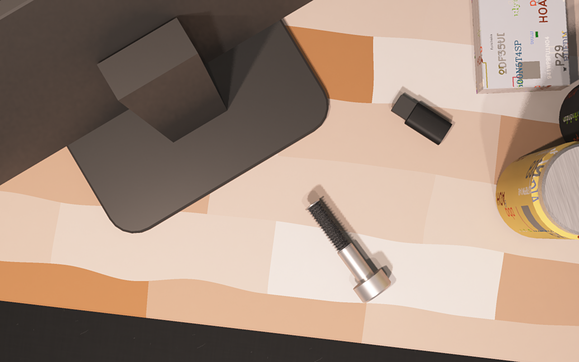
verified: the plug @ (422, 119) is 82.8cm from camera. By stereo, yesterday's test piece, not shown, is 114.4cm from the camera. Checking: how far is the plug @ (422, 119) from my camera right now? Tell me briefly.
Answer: That's 82.8cm.
